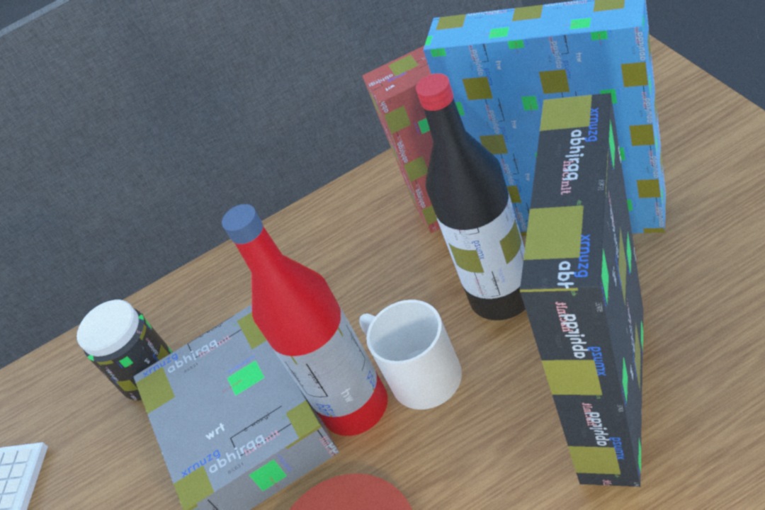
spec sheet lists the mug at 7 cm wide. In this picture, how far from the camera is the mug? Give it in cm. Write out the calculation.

True size ≈ 7.0 cm, as given
Endpoints: (379, 369), (448, 339)
Size in pixels = √((448 − 379)² + (369 − 339)²) = 75 px
Focal length ≈ 890 px
Depth = focal length × true size ÷ size in pixels = 890 × 7.0 ÷ 75 = 83.1 cm
